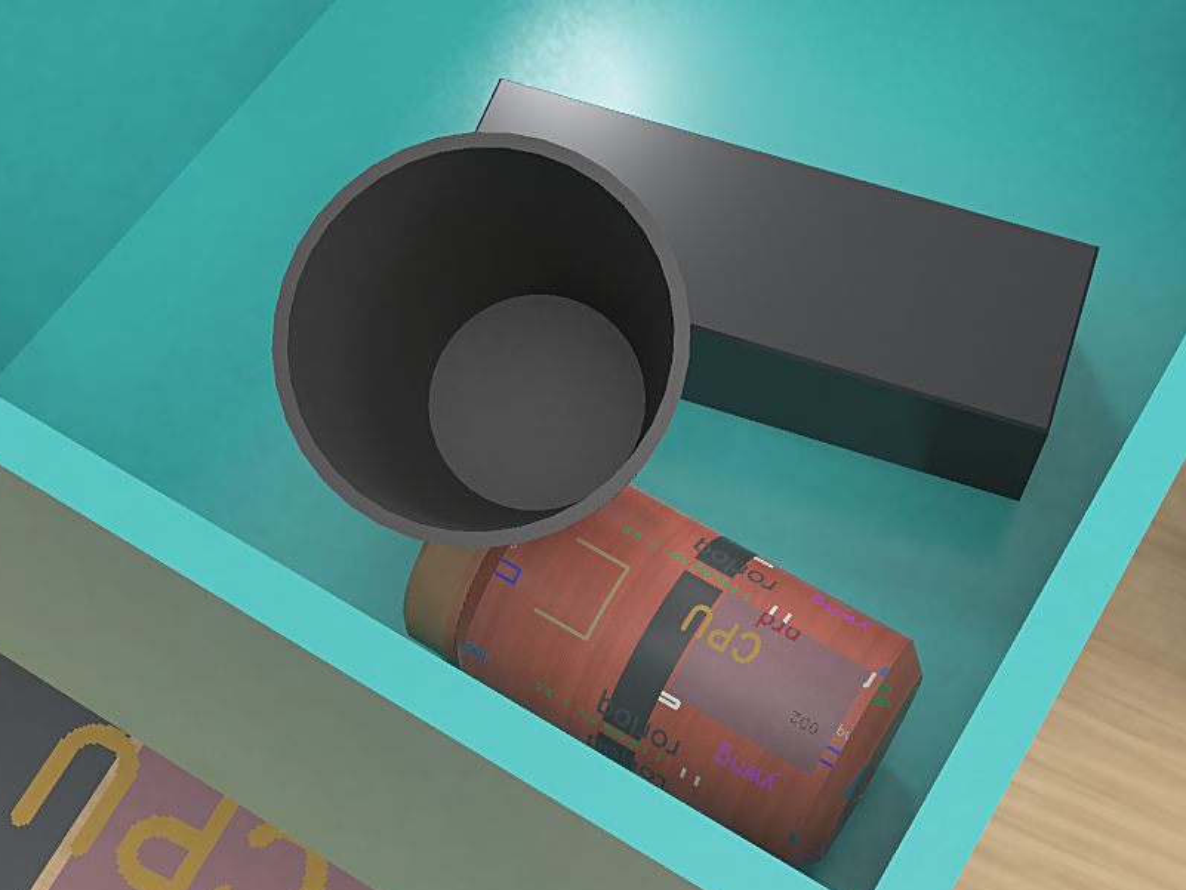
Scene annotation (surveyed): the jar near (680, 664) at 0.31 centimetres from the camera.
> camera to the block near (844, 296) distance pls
49 centimetres.
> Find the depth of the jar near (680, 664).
Roughly 42.1 centimetres. The 0.31 centimetres figure must have the wrong number or unit.
